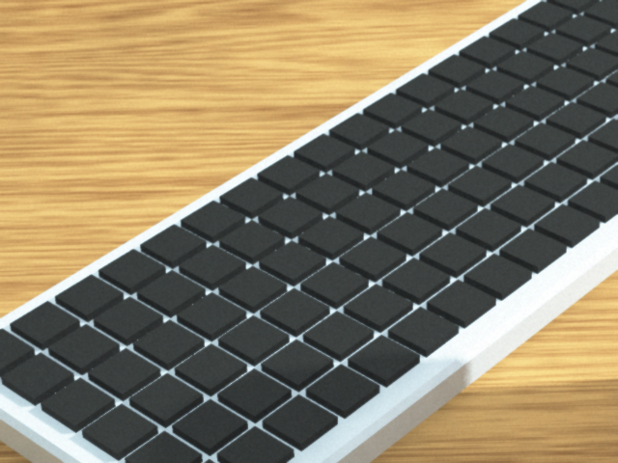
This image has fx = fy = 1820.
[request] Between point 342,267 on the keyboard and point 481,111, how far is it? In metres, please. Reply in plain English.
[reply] About 0.11 meters.
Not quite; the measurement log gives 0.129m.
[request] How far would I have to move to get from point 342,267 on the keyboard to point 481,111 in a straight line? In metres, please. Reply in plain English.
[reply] From what you told me, 0.129 meters.
